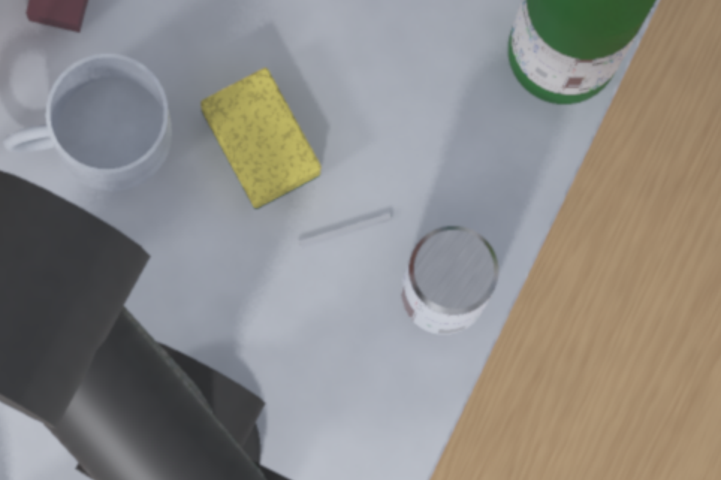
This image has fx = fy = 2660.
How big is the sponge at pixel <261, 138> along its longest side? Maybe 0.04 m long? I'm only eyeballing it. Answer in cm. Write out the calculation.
Depth ≈ 203.4 cm
Edges: (232, 85), (290, 191)
Apparent size = sqrt((290 - 232)^2 + (191 - 85)^2) = 121 px
True size = depth * apparent size / focal length = 203.4 * 121 / 2660 = 9.3 cm
